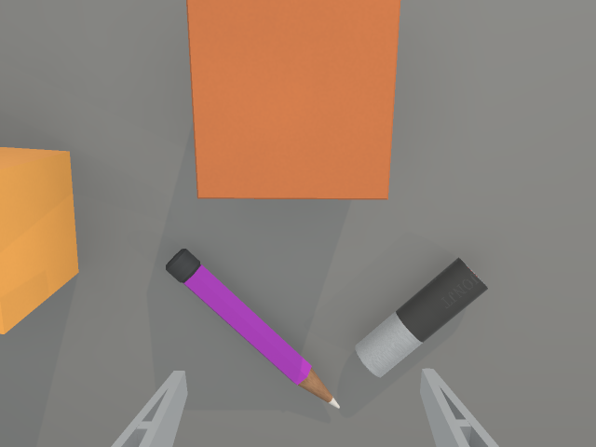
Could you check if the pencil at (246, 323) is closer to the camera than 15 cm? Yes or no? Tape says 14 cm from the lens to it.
yes
